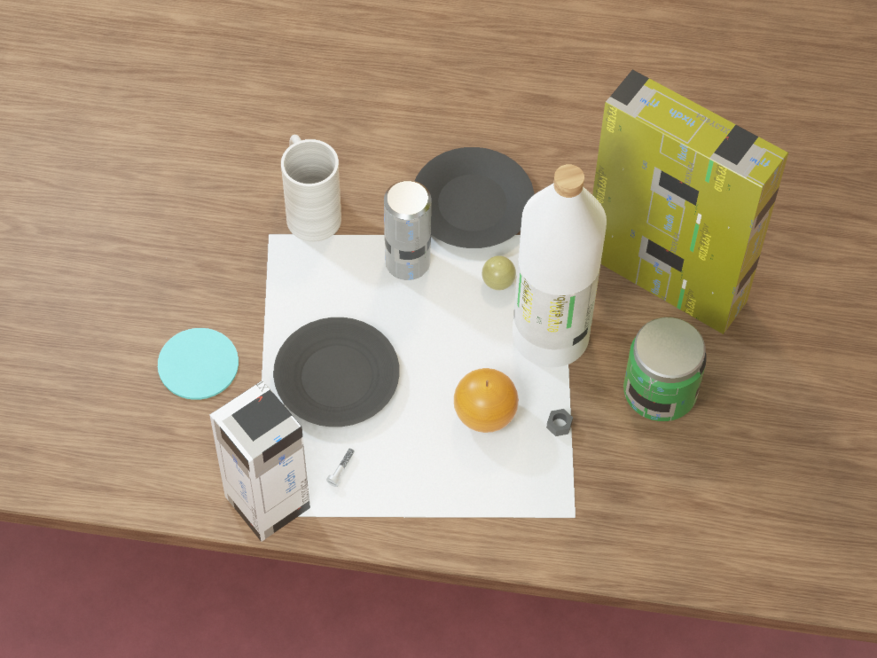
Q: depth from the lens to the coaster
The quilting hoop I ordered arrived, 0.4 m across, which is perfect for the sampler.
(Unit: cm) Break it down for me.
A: True size ≈ 9.1 cm
Opposite edges: (158, 364), (238, 364)
Apparent size = 238 − 158 = 80 px
Focal length ≈ 1950 px
Depth = focal length × true size / apparent size = 1950 × 9.1 / 80 = 221.8 cm
